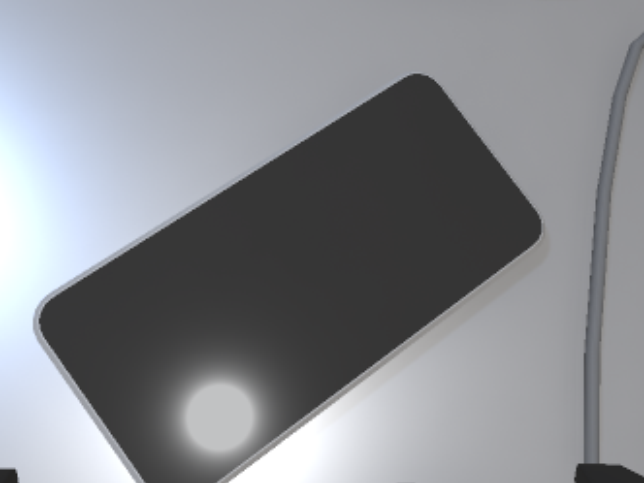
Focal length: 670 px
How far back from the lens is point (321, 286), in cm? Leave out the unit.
19.4

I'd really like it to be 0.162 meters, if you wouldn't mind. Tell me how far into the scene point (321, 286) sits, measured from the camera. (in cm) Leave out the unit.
19.4

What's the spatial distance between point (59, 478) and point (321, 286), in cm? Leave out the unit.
8.9

